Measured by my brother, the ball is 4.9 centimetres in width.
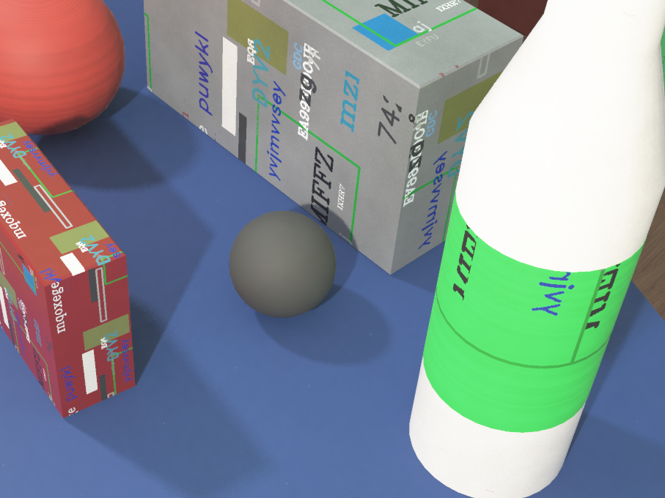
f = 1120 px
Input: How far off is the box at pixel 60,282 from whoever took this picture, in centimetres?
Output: 43.2
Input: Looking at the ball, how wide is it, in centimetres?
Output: 4.9
